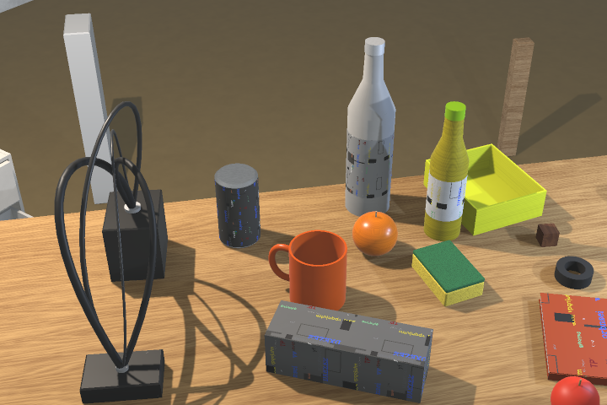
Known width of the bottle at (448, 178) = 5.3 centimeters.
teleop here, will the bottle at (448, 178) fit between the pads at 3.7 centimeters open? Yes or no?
no
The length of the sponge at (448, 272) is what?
It's 9.5 centimeters long.
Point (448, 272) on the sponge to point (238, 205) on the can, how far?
I get 29.5 centimeters.
